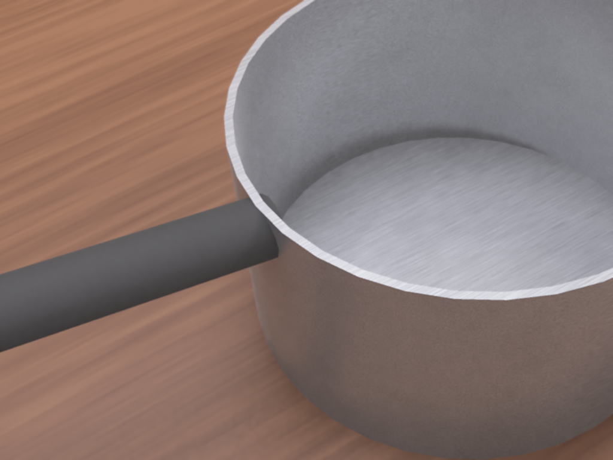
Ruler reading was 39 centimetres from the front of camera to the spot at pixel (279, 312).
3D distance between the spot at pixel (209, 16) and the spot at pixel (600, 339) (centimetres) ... 30
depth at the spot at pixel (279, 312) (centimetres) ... 39
